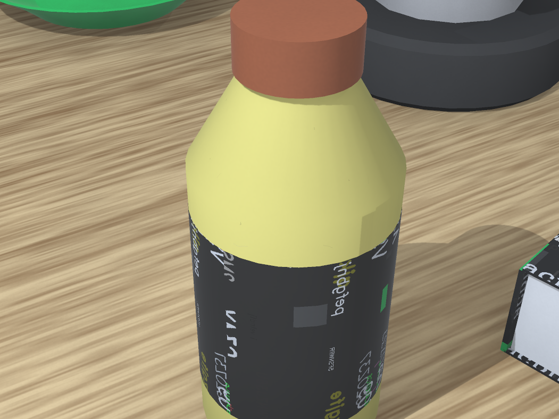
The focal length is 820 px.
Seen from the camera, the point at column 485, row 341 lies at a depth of 27.1 cm.
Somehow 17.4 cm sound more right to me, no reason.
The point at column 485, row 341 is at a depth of 27.1 cm.
